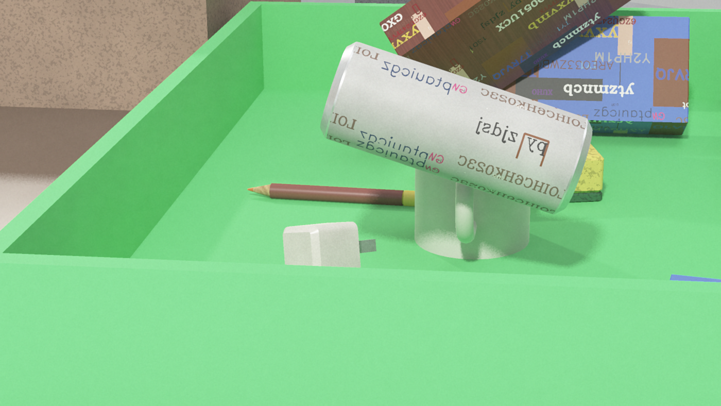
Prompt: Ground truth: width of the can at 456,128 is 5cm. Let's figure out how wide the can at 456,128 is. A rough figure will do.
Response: 5cm

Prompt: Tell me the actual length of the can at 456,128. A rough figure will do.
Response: Approximately 13cm

